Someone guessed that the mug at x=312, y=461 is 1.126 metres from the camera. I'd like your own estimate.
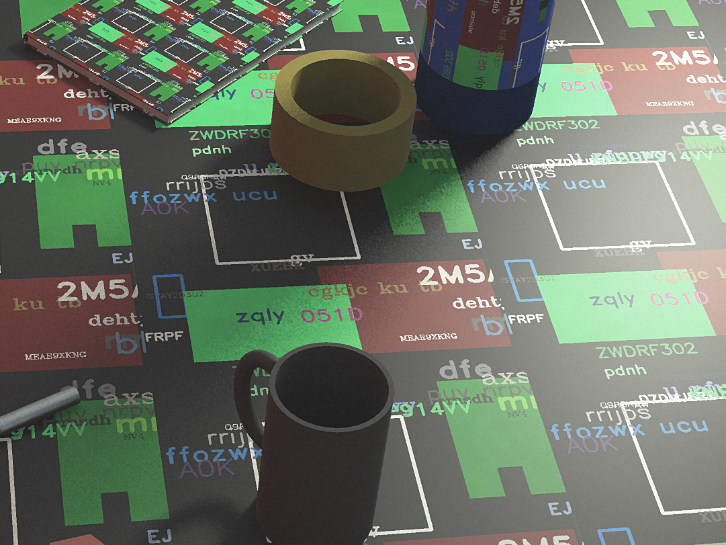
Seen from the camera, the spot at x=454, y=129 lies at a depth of 1.372 metres.
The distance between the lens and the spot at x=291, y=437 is 1.013 metres.
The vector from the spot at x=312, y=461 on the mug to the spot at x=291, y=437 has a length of 0.017 metres.
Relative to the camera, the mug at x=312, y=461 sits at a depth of 1.016 metres.
